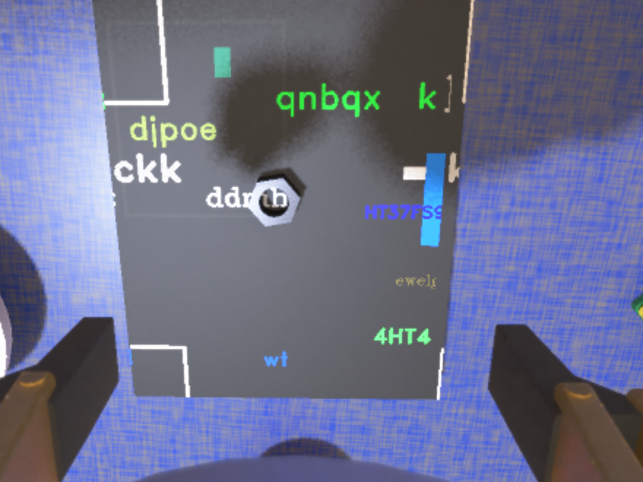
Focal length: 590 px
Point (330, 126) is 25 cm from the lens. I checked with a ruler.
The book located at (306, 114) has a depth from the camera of 24.8 cm.
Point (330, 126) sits 25 cm from the camera.
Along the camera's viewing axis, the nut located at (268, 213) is 25.4 cm out.
